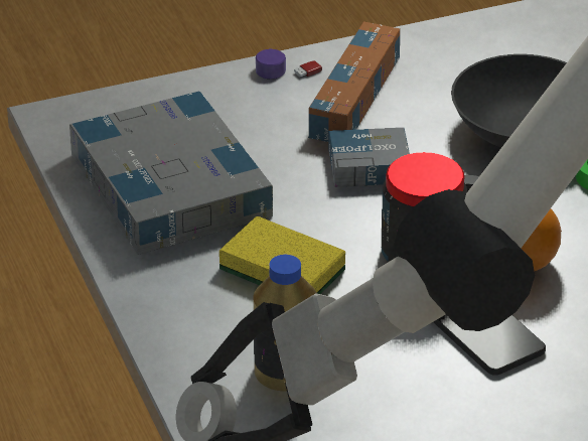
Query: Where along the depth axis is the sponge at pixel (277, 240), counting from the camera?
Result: Somewhere near 240 cm.
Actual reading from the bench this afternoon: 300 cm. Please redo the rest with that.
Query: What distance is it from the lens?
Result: 300 cm, as you mentioned.
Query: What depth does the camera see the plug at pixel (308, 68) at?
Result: The camera is 336 cm from the plug at pixel (308, 68).
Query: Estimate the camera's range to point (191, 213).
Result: The camera is 303 cm from point (191, 213).
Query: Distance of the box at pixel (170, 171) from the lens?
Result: It's 308 cm away.
